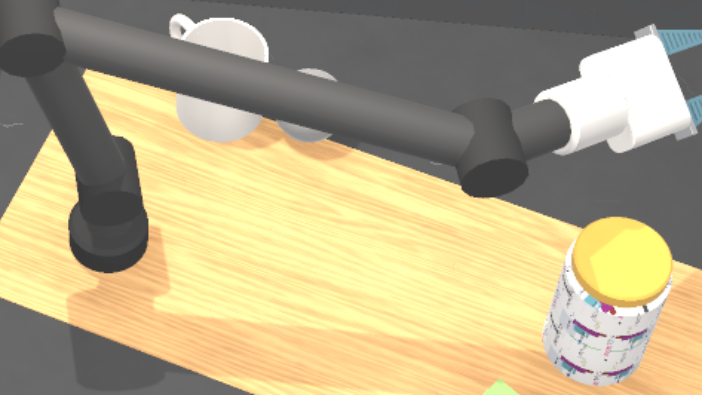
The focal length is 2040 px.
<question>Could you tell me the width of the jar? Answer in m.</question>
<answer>0.08 meters</answer>
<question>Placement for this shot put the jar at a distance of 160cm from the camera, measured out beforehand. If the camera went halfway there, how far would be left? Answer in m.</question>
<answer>0.8 meters</answer>
